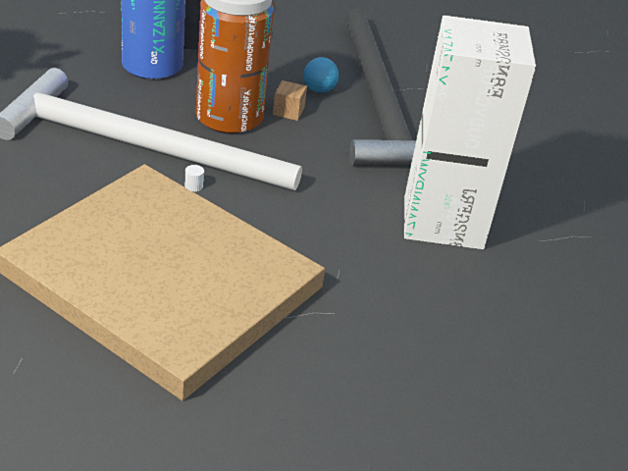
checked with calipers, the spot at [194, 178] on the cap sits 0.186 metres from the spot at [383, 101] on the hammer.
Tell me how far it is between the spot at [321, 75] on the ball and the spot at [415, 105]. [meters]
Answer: It comes to 0.085 metres.
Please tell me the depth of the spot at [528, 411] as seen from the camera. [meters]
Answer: 0.6 metres.
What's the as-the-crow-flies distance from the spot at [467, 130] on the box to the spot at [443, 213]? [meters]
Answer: Straight line: 0.068 metres.
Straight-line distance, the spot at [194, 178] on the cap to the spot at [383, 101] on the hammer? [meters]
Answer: Straight line: 0.186 metres.
